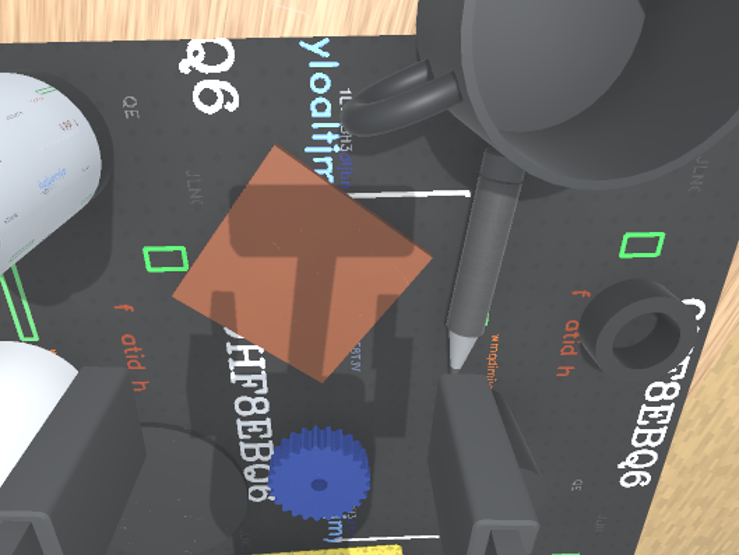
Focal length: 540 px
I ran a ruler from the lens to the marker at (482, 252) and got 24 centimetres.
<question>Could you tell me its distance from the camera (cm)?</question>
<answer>24</answer>
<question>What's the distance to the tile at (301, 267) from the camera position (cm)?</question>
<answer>25</answer>
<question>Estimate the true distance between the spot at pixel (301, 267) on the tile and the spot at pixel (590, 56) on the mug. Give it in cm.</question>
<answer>14.7</answer>
